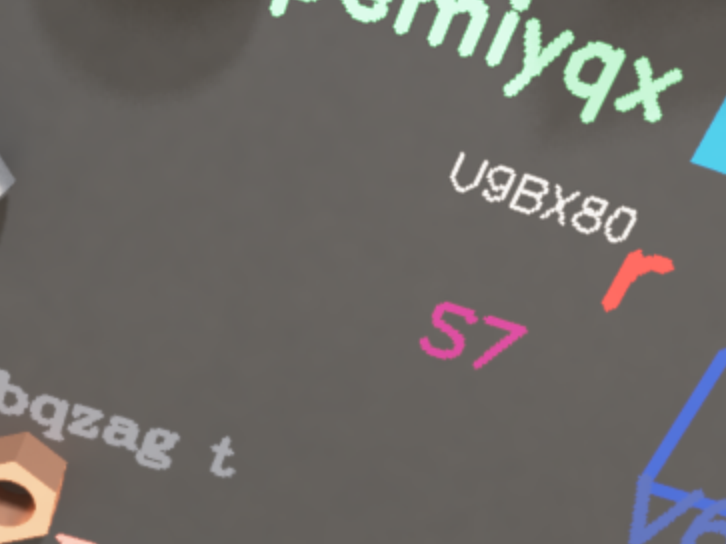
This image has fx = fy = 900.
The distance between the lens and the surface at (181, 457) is 195 mm.
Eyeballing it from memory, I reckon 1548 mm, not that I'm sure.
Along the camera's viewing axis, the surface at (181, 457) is 195 mm out.
